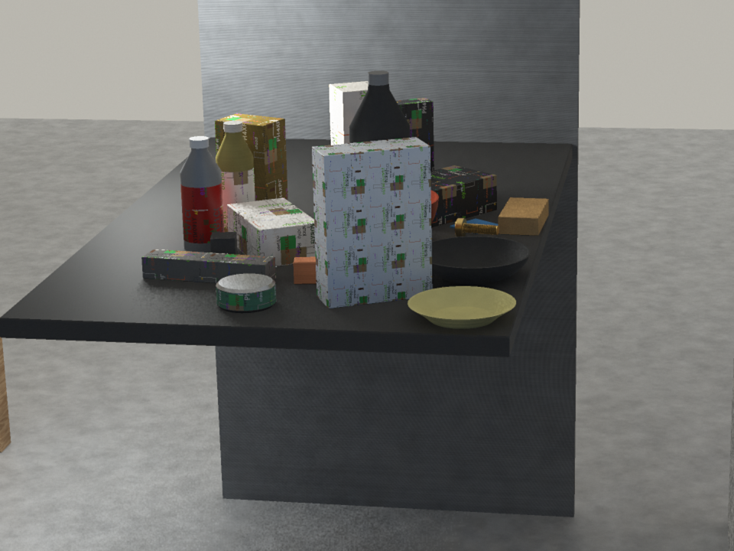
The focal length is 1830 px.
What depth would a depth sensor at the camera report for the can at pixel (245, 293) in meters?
It's 2.6 metres away.
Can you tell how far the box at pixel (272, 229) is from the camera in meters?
It's about 2.8 metres away.
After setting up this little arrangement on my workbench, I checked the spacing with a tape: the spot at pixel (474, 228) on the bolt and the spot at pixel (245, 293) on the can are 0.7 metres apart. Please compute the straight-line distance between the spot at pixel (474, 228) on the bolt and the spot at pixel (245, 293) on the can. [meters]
It comes to 0.7 metres.
